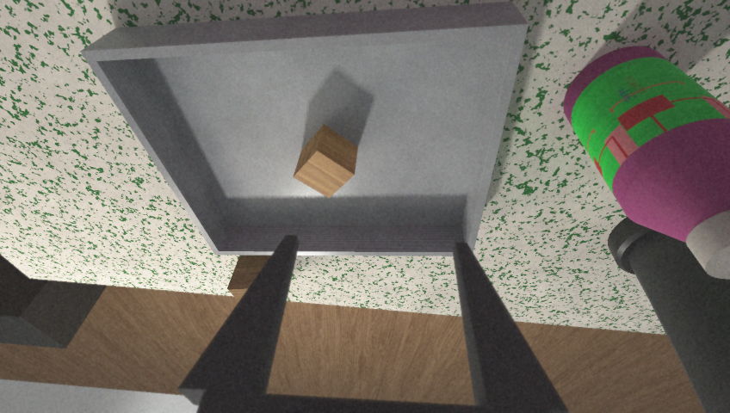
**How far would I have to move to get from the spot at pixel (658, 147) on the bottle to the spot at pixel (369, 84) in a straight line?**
Roughly 15.1 cm.

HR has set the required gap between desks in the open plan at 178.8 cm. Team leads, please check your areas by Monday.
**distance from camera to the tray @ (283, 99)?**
Roughly 23 cm.

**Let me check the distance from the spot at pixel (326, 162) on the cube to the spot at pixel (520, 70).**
Roughly 13.2 cm.

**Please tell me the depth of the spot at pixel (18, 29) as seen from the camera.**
Roughly 21.1 cm.

